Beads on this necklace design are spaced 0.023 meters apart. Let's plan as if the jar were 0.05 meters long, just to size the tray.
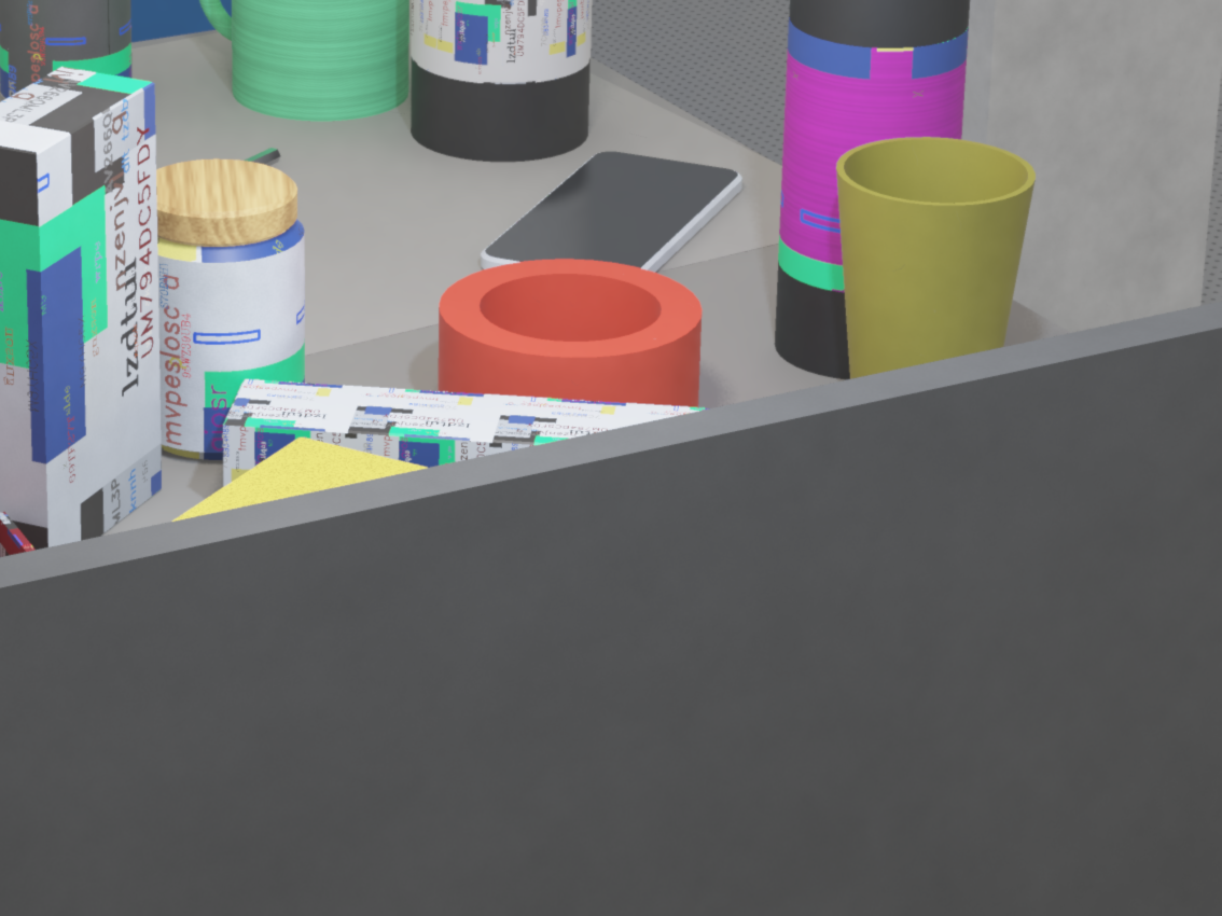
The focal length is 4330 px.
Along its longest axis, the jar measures 0.1 meters.
